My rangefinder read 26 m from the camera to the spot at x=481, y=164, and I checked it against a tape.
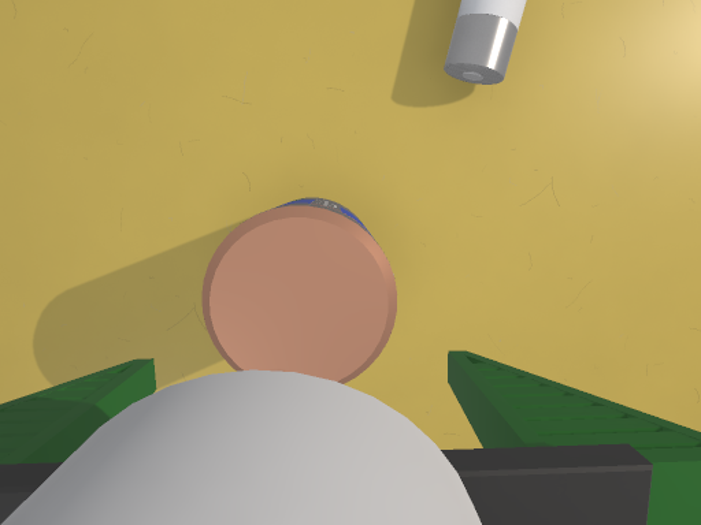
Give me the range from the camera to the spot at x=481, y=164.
About 26.1 centimetres, going by the photo. Is 26 m a typo?
